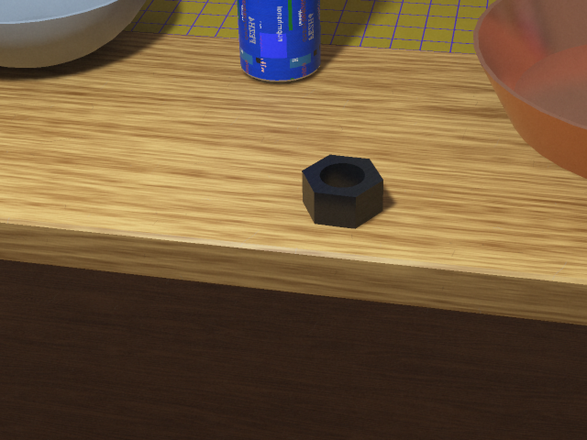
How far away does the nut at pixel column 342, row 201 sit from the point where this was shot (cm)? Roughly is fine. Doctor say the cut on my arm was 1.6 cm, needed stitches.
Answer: 58
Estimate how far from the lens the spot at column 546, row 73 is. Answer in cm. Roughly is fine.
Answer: 72
